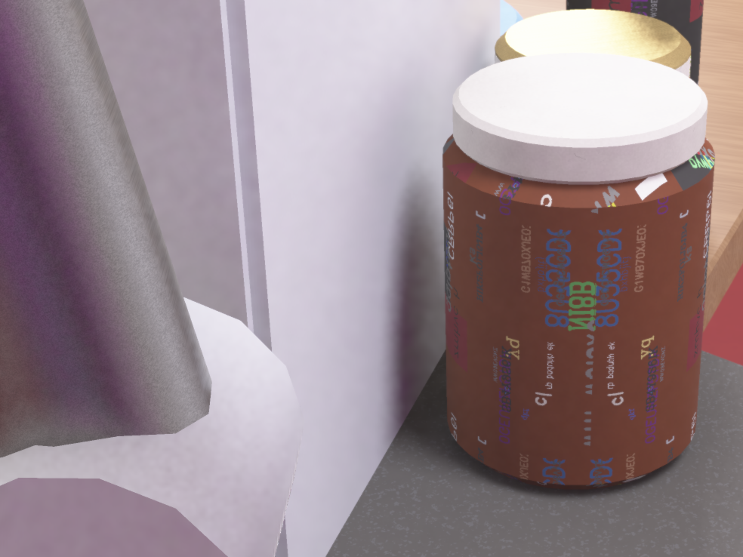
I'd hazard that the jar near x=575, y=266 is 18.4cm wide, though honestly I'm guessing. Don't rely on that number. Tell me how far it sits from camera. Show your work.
Real size ~ 8.5 cm
Endpoints: (445, 271), (706, 271)
Size in pixels = 706 - 445 = 261 px
Focal length ~ 1620 px
Depth = focal length * real size / size in pixels = 1620 * 8.5 / 261 = 52.8 cm
